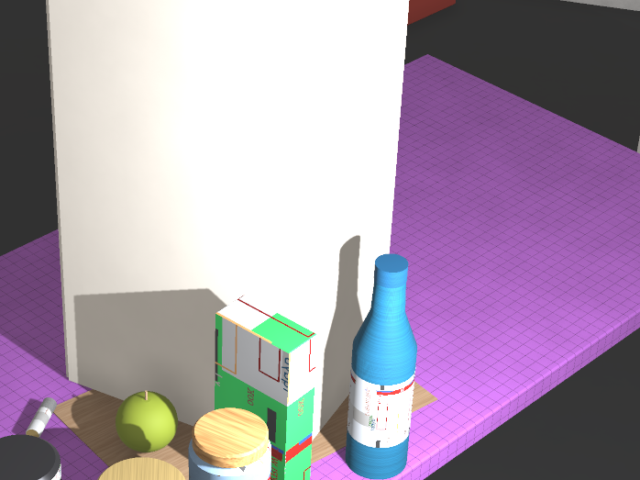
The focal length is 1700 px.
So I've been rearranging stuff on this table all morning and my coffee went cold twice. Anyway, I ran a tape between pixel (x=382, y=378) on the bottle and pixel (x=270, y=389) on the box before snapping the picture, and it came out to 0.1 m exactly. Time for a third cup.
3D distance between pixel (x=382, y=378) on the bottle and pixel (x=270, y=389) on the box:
0.1 m
